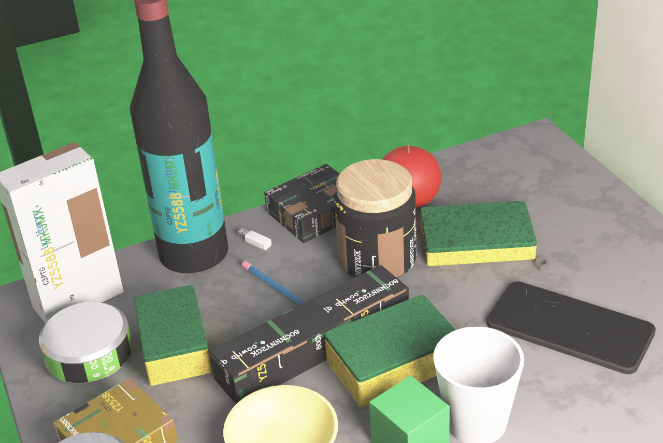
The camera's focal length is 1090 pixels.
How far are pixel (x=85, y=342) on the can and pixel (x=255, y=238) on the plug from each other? ~9in
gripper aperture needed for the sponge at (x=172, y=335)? ~2in
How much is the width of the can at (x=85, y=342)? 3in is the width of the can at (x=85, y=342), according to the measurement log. 3in
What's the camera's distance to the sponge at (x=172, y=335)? ~37in
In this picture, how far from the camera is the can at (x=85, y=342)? ~37in
